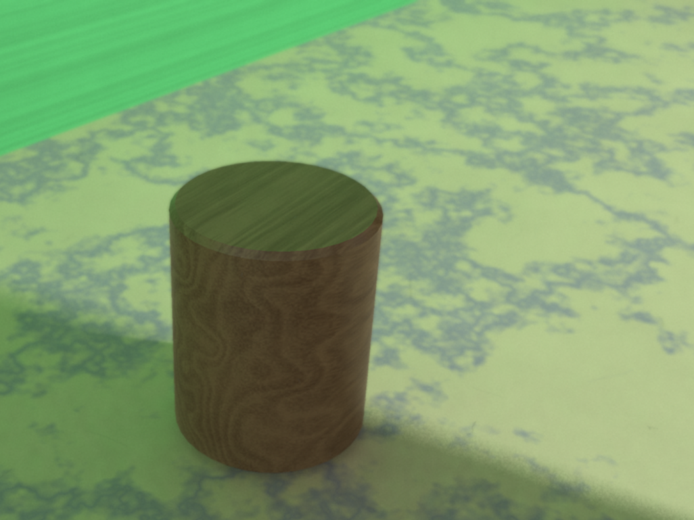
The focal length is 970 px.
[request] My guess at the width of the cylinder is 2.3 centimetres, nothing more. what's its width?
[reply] 4.6 centimetres
